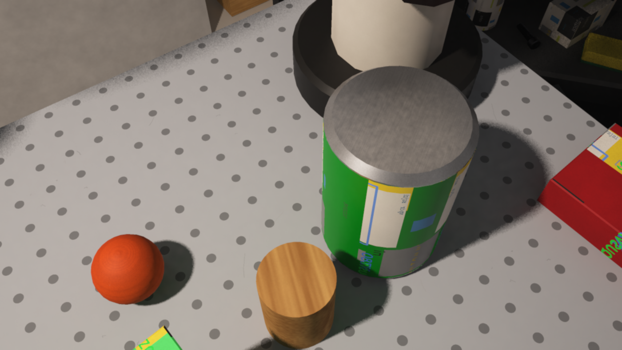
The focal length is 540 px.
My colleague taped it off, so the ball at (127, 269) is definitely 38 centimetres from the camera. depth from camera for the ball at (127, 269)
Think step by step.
Distance from the camera ≈ 38.0 cm, as given
There's nothing to calculate: the depth is 38.0 cm.
